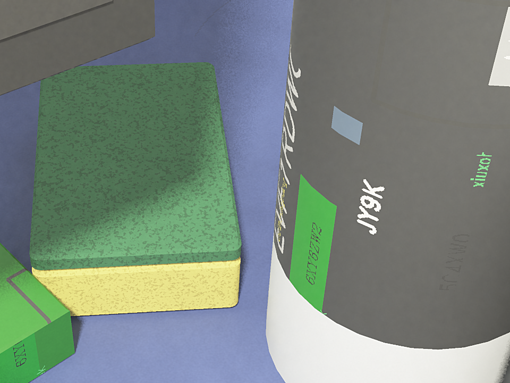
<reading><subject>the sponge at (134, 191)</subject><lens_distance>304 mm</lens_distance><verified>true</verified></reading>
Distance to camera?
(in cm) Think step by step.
Depth: about 30.4 cm, as given
No estimate is needed, so the answer is 30.4 cm.
